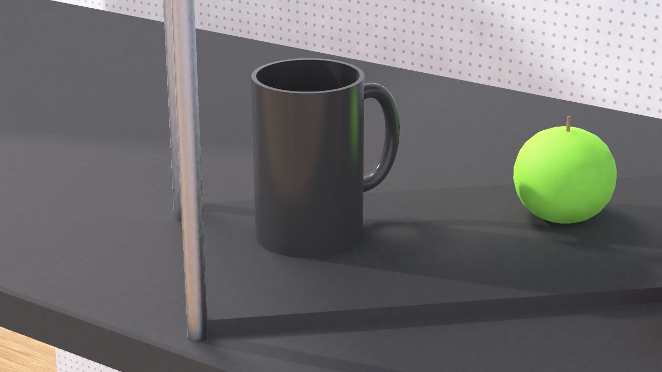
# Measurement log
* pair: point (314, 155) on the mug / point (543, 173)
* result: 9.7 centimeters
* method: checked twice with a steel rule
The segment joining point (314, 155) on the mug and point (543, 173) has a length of 9.7 centimeters.
